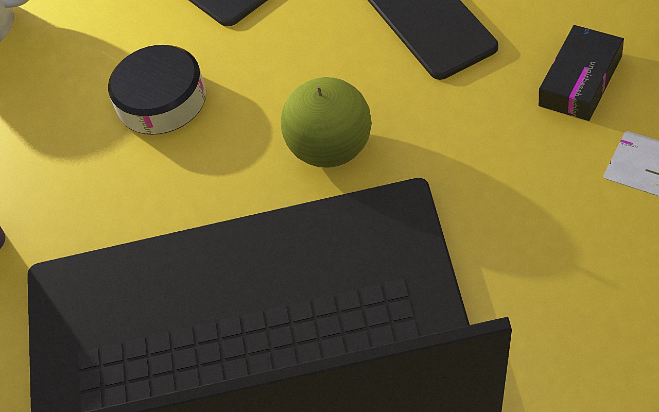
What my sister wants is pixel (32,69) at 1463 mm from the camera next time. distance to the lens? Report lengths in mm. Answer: Somewhere near 1117 mm.
